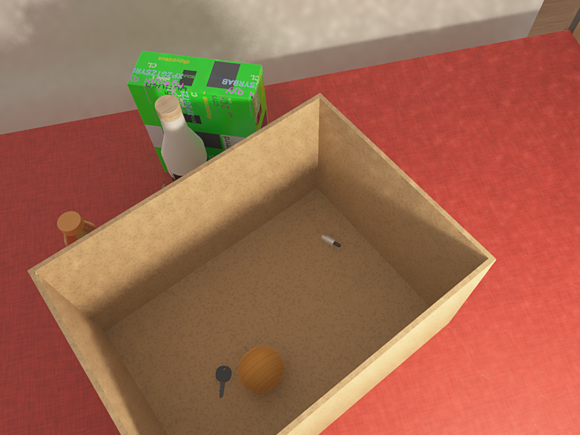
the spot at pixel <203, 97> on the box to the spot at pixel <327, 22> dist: 45 centimeters
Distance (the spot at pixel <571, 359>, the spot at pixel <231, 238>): 51.2 centimeters
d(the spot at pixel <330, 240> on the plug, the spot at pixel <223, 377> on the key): 25.3 centimeters
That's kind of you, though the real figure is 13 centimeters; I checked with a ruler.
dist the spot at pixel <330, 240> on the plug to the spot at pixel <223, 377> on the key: 13 centimeters
